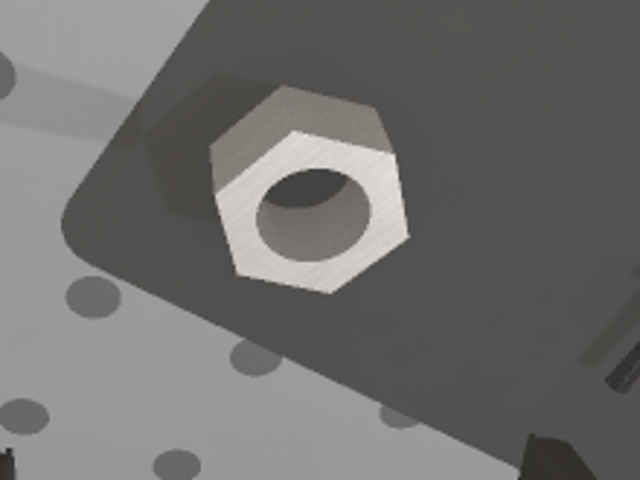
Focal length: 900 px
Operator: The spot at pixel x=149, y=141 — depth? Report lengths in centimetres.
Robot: 20.4
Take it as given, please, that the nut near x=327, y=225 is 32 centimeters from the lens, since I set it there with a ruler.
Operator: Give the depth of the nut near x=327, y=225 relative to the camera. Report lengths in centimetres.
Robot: 32
